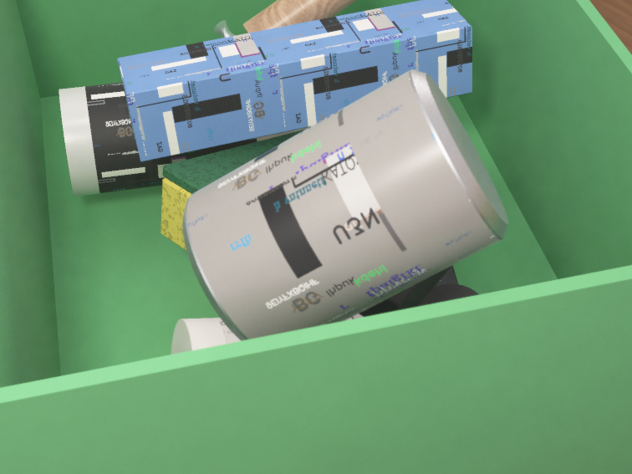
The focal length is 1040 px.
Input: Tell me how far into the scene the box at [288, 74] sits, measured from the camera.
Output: Approximately 0.541 metres.
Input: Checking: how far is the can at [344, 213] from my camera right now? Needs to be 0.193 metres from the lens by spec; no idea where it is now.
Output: Somewhere near 0.376 metres.
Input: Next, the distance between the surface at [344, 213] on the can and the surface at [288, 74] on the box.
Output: roughly 0.183 metres
